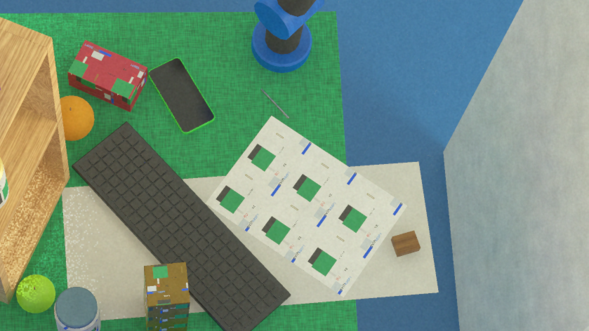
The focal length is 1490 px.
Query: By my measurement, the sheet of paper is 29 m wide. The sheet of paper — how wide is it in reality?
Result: It looks closer to 0.21 m, so I'd double-check that 29 m.
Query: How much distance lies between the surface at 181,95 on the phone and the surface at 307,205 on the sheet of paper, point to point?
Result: ~0.31 m.
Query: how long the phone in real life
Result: ~0.14 m.
